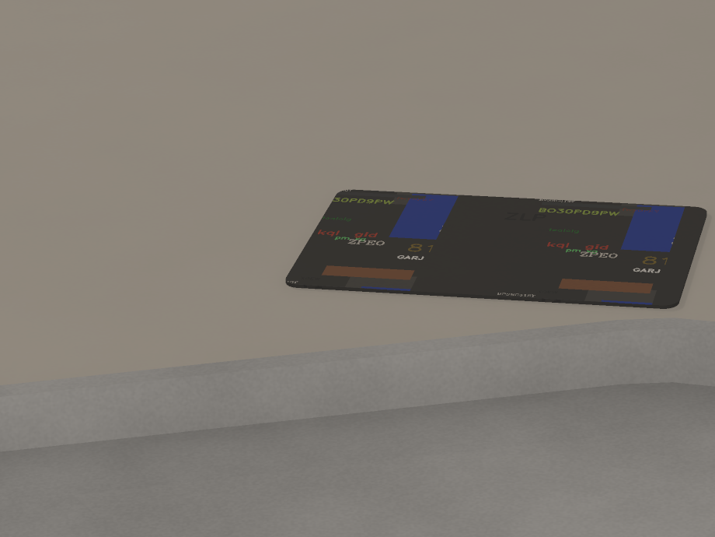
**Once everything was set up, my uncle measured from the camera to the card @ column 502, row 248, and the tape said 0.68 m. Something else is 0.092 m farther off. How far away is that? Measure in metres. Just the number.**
0.772

